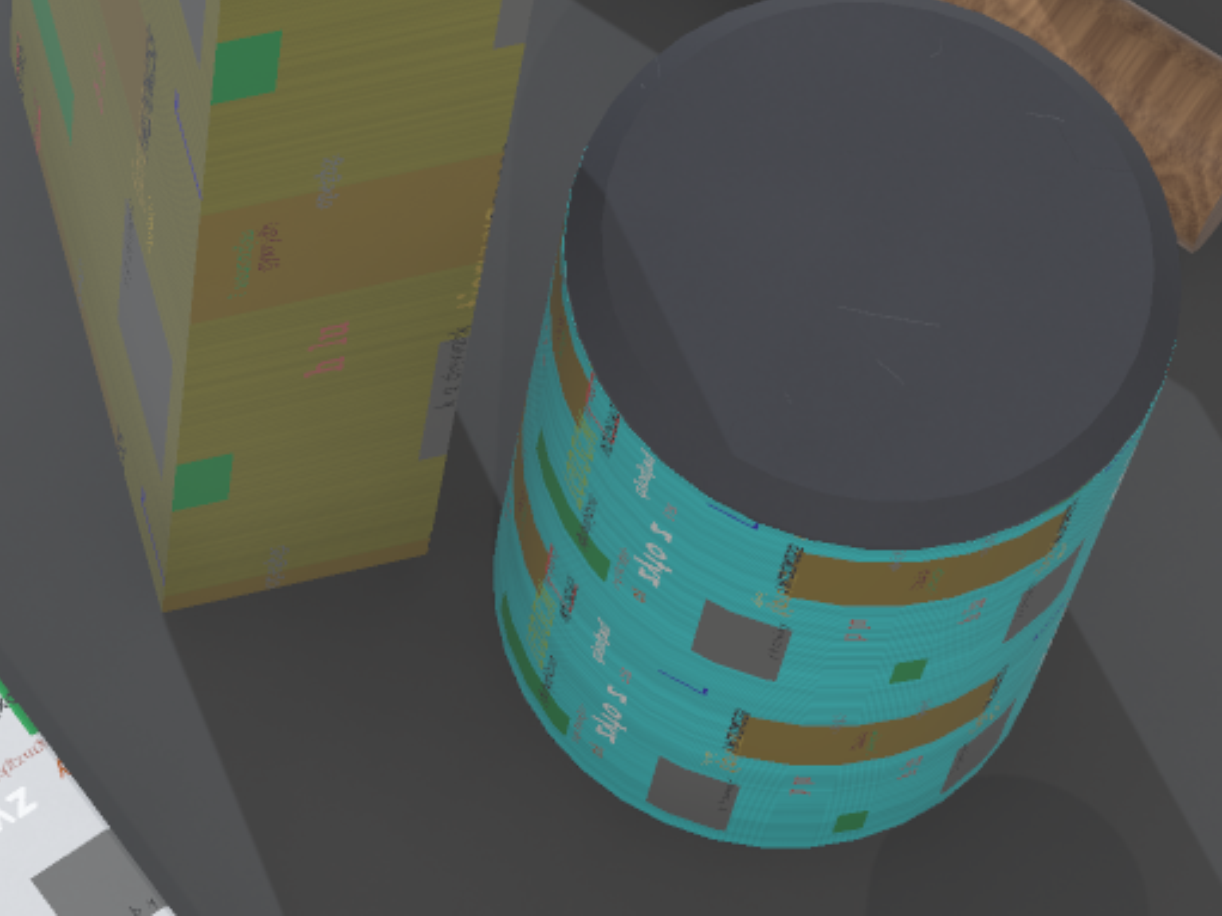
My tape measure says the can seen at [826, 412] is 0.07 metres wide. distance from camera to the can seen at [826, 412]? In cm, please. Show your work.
Real span = 7.0 cm (given)
Edge pixels: (541, 325), (1106, 513)
Span in the image = √((1106 − 541)² + (513 − 325)²) = 595 px
Focal length ≈ 6220 px
Depth = focal length × real span / span in the image = 6220 × 7.0 / 595 = 73.2 cm
